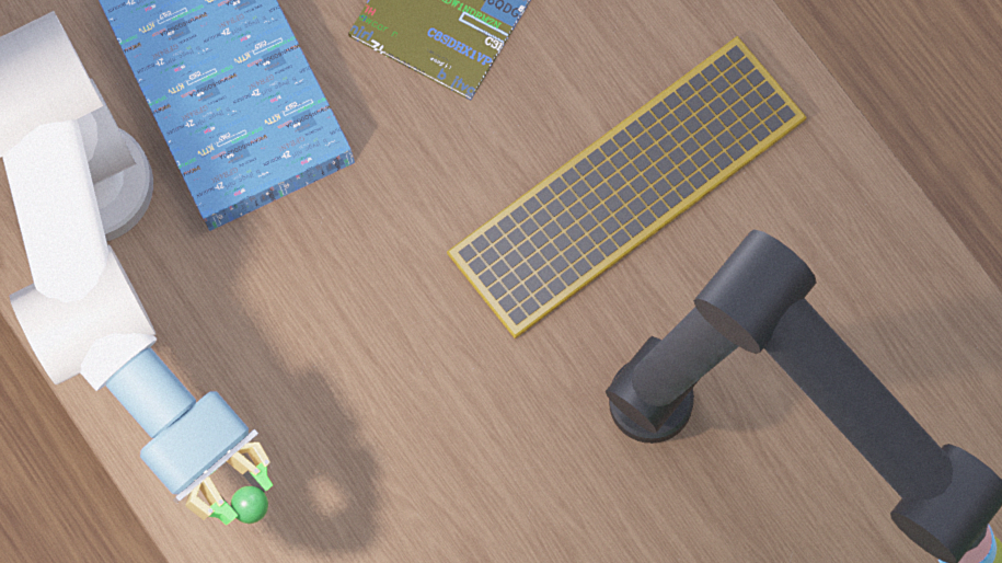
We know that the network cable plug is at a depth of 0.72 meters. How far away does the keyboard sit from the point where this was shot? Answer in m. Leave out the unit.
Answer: 2.89
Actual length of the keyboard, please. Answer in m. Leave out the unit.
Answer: 0.43
